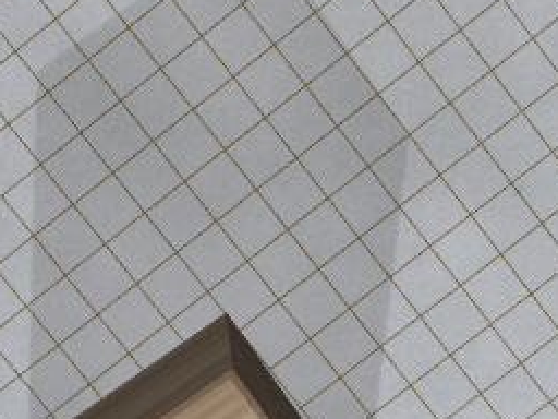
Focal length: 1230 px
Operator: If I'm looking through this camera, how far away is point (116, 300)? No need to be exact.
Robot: Close to 8in.
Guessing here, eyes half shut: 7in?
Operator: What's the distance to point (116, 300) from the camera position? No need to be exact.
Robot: Roughly 8in from the viewpoint.
